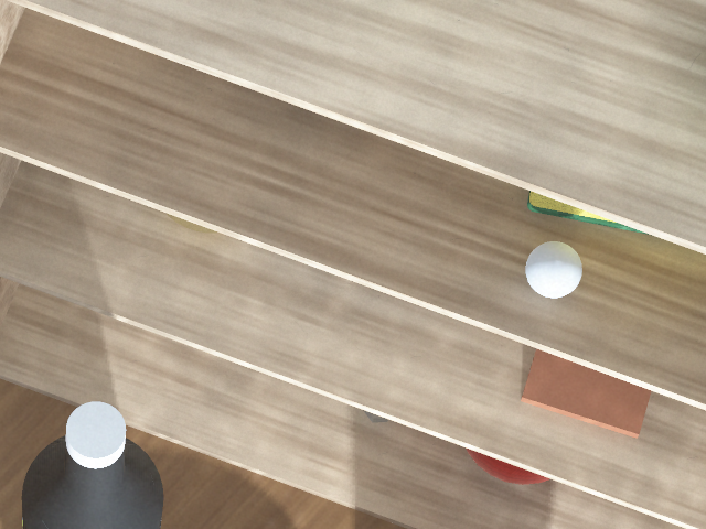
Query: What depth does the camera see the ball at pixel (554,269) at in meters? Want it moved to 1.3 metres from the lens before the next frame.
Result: 1.47 metres
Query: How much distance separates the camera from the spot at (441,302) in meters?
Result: 1.48 metres
